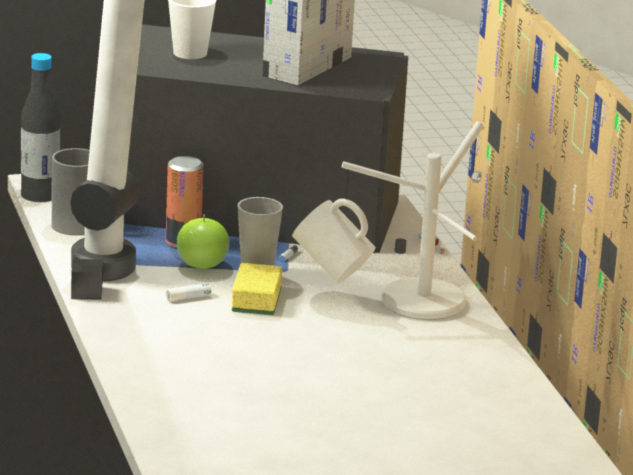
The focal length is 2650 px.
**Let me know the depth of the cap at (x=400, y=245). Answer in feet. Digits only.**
13.2

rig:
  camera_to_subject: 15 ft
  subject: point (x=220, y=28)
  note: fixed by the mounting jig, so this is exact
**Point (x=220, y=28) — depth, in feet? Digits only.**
15

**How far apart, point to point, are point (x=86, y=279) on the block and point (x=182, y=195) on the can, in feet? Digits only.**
0.8

